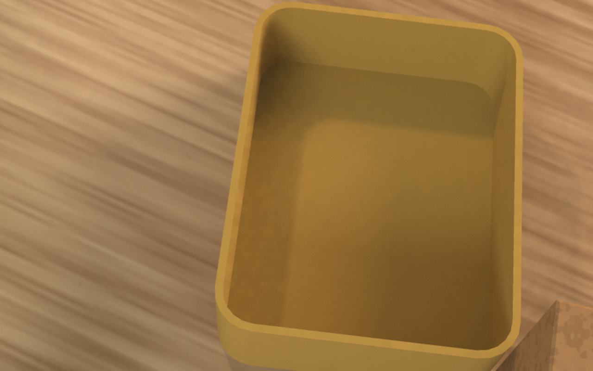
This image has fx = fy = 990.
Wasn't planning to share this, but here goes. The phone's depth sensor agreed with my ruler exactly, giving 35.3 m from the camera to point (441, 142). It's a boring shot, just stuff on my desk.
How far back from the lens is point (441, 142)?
35.3 m can't be right. It looks like about 35.3 cm.
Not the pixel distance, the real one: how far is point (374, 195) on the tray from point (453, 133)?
roughly 3.8 cm
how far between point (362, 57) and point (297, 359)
roughly 11.5 cm
